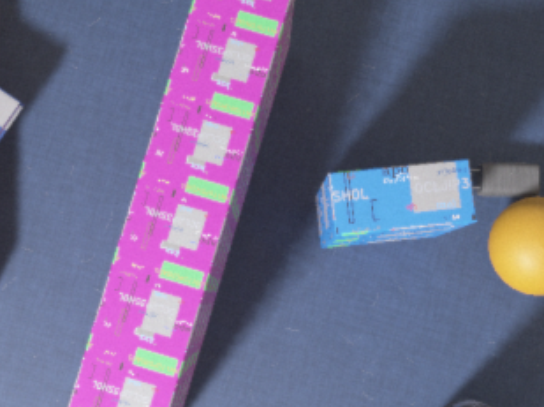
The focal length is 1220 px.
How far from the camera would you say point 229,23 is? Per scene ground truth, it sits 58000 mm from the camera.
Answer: That 58000 mm doesn't fit this picture. I'd estimate 713 mm.
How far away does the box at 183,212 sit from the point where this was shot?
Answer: 704 mm.
